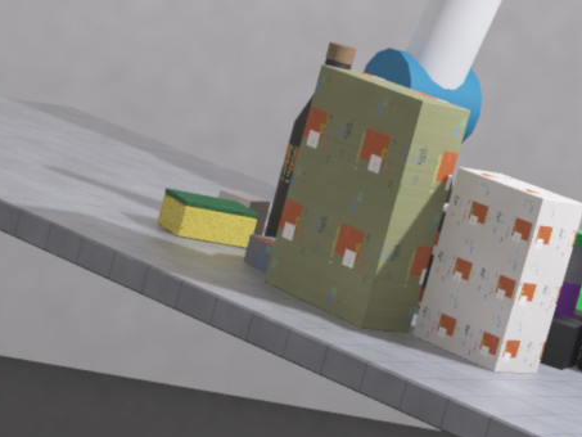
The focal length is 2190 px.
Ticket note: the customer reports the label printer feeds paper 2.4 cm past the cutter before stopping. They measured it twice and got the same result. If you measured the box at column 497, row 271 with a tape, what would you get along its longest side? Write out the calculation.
Depth ~ 203.5 cm
Endpoints: (471, 362), (522, 183)
Apparent size = sqrt((522 - 471)**2 + (362 - 183)**2) = 186 px
Actual size = depth * apparent size / focal length = 203.5 * 186 / 2190 = 17.3 cm
